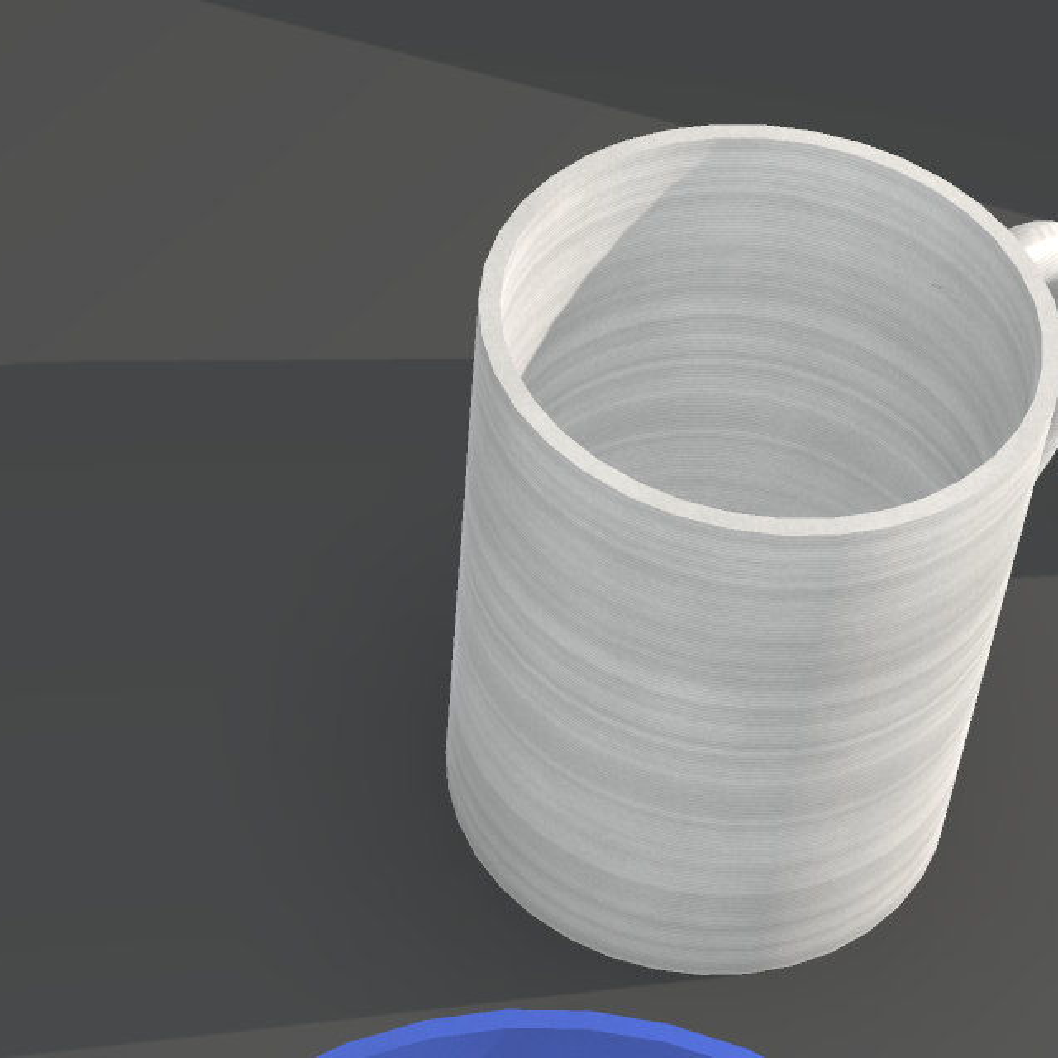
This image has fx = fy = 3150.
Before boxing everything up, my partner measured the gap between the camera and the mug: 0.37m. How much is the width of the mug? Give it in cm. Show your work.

Distance from the camera = 37.0 cm (given)
Edges: (466, 461), (992, 634)
Size in the image = sqrt((992 - 466)**2 + (634 - 461)**2) = 554 px
Real size = distance from the camera * size in the image / focal length = 37.0 * 554 / 3150 = 6.5 cm
